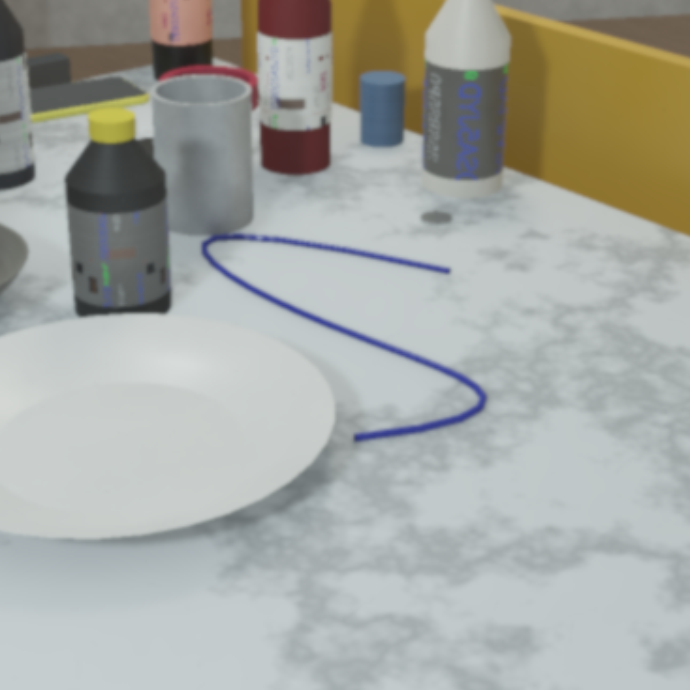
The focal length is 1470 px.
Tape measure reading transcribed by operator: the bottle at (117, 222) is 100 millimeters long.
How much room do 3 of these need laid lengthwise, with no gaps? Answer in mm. 300 millimeters
